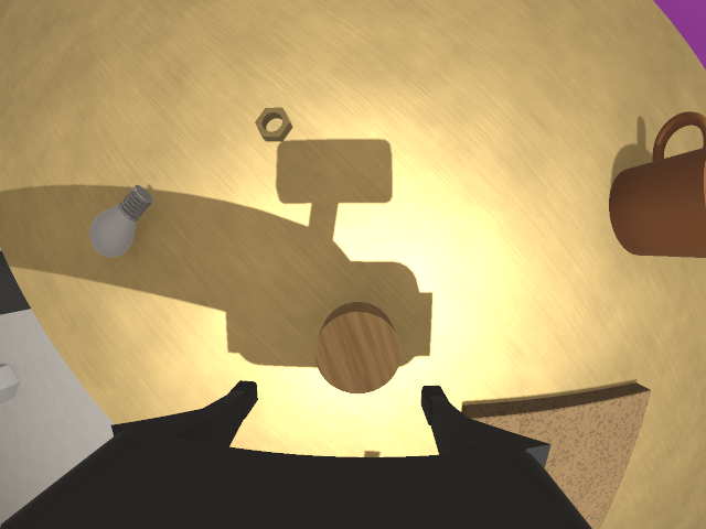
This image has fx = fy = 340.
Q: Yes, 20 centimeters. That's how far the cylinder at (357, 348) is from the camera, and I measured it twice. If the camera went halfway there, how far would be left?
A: Going by the figure you gave, it's 10 centimeters.
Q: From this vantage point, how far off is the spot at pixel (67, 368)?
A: That's 118.2 centimeters.
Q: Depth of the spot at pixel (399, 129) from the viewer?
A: 23.2 centimeters.
